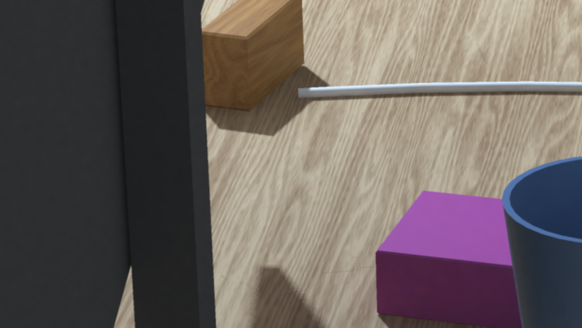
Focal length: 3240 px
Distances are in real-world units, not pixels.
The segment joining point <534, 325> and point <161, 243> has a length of 0.16 m.
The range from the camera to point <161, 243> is 1.226 m.
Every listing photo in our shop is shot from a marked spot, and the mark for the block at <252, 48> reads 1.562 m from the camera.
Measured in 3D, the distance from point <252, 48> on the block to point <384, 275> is 0.242 m.
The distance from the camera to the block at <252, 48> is 1.562 m.
